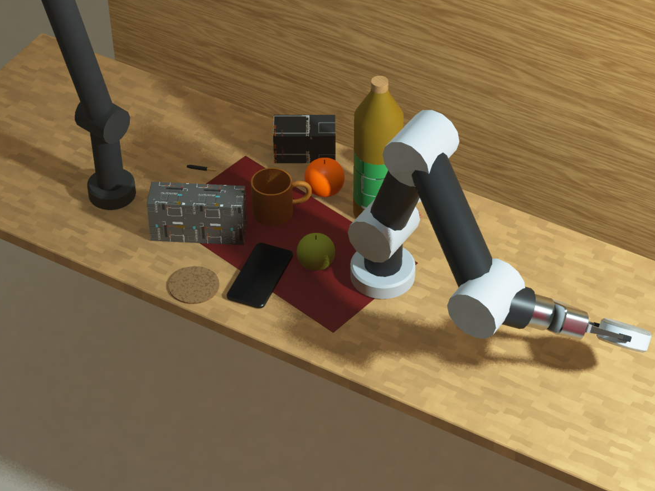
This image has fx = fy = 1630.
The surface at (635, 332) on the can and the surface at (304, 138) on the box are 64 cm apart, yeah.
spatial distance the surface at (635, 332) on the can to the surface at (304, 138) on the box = 64 cm
